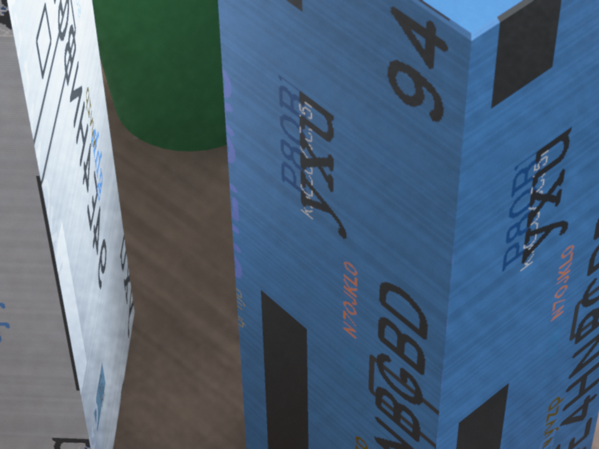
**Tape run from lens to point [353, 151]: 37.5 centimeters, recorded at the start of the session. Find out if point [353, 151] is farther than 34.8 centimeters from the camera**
Yep.

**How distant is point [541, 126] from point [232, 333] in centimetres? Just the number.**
23.1

